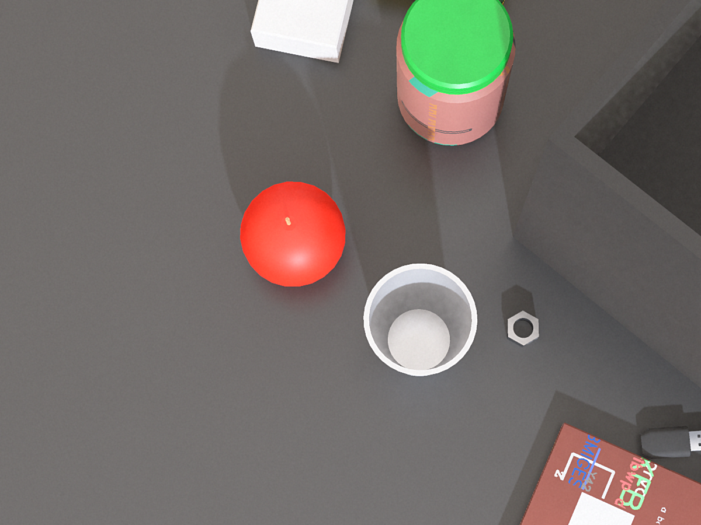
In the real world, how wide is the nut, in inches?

0.9

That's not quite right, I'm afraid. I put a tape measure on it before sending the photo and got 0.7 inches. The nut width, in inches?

0.7

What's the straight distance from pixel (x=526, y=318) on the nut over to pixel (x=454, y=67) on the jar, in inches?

5.6

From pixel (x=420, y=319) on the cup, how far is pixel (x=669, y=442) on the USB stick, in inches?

5.5

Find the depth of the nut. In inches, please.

26.9

